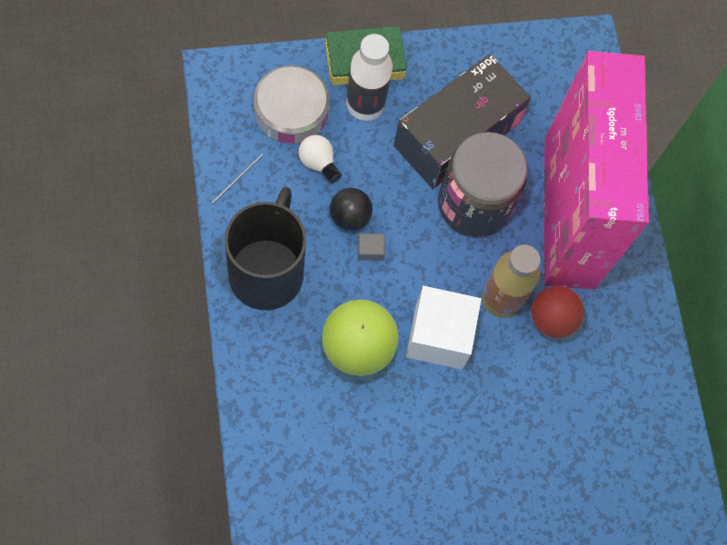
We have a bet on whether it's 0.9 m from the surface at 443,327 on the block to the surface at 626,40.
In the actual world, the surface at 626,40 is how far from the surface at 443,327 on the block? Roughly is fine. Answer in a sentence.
From the surface at 443,327 on the block to the surface at 626,40 it is 1.2 m.
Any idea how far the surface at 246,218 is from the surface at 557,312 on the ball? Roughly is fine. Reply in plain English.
Straight-line distance, the surface at 557,312 on the ball to the surface at 246,218: 0.3 m.
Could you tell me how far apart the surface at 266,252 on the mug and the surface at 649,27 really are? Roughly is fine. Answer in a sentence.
Measured in 3D, the distance from the surface at 266,252 on the mug to the surface at 649,27 is 1.3 m.
